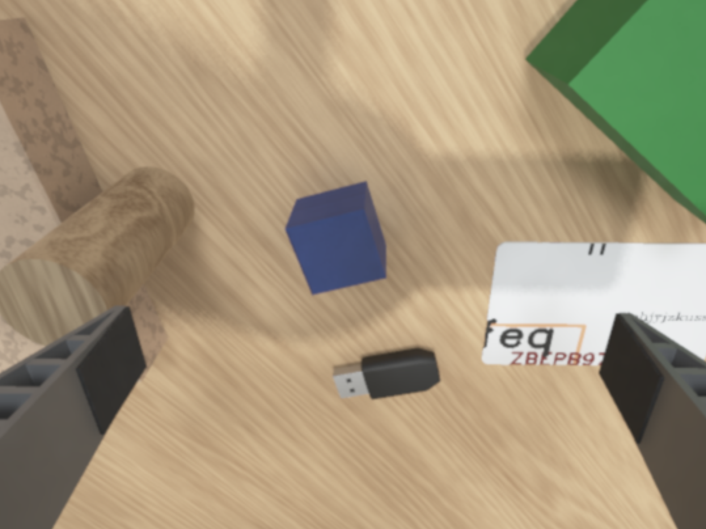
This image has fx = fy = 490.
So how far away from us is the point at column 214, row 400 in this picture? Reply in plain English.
That's 20.9 centimeters.
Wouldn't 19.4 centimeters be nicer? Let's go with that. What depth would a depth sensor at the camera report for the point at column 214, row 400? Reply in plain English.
I'd say 20.9 centimeters.
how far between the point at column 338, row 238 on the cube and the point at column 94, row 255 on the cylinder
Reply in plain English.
Somewhere around 6 centimeters.
